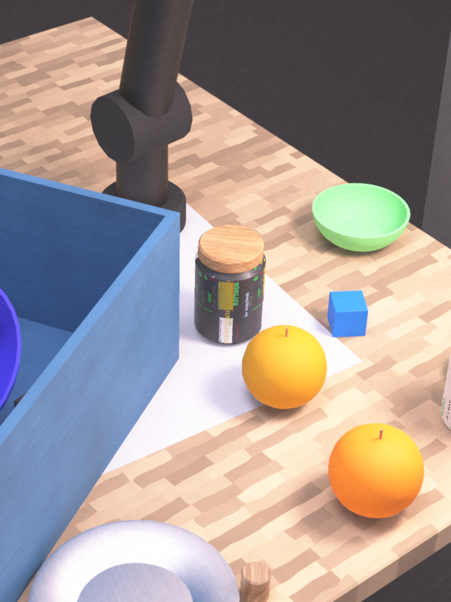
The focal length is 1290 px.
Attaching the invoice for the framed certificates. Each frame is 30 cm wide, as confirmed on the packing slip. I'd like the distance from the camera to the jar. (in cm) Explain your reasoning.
Actual size: about 11.6 cm
Opposite edges: (228, 344), (231, 225)
Apparent size = sqrt((231 - 228)^2 + (344 - 225)^2) = 119 px
Distance from the camera = focal length * actual size / apparent size = 1290 * 11.6 / 119 = 125.7 cm
